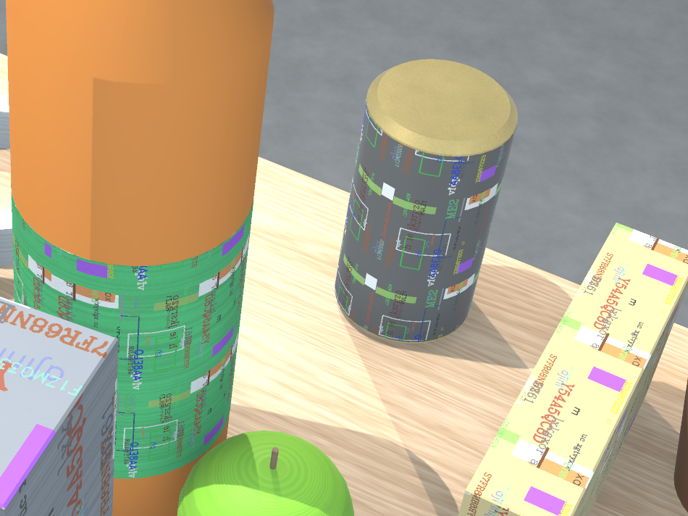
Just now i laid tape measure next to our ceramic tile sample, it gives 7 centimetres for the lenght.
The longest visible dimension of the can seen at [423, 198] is 13 centimetres.
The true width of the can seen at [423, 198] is 6 centimetres.
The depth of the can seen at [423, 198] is 67 centimetres.
